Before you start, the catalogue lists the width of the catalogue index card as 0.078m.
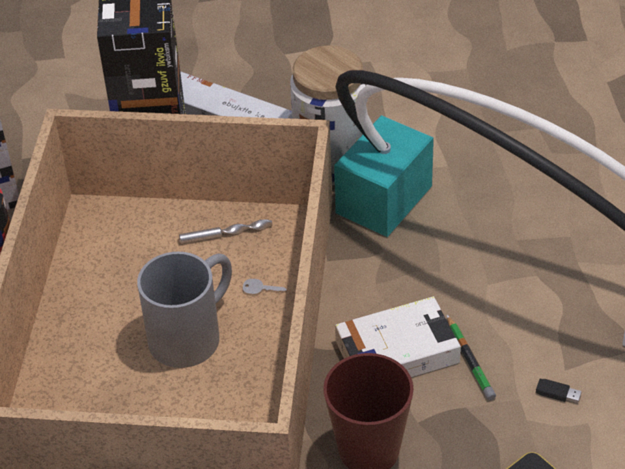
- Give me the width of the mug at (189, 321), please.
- 0.07m
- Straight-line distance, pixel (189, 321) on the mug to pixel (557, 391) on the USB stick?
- 0.36m
